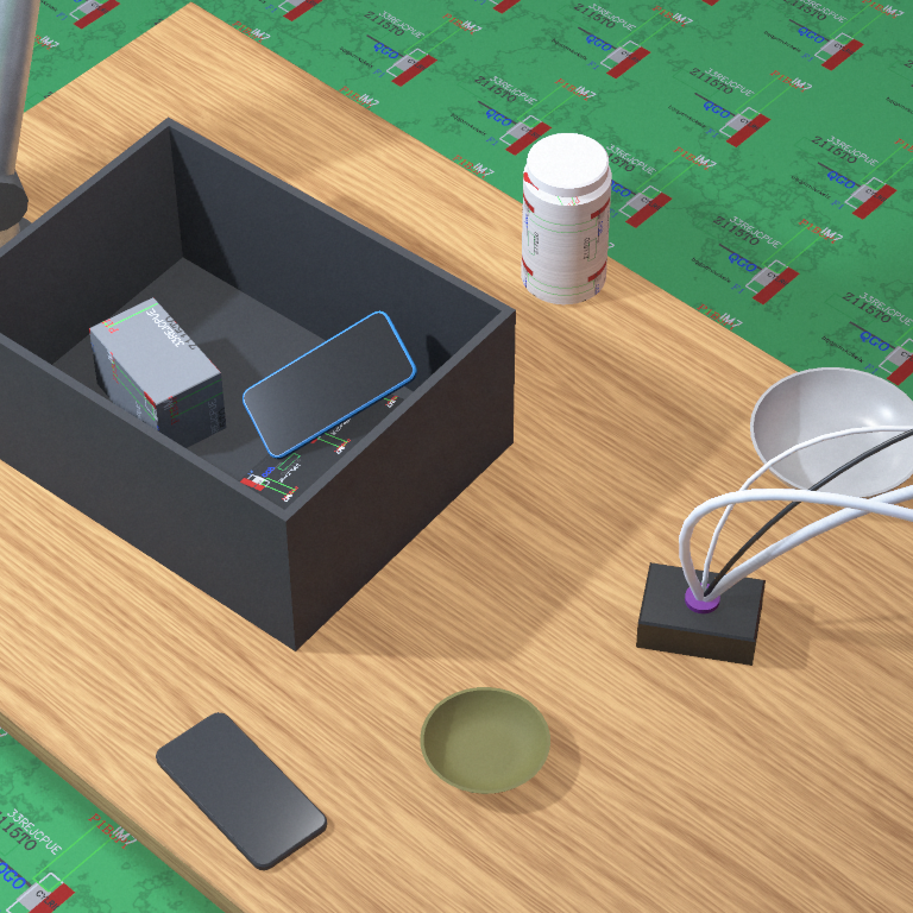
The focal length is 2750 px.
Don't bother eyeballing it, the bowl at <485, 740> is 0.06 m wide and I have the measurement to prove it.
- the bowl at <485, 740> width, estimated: 0.06 m
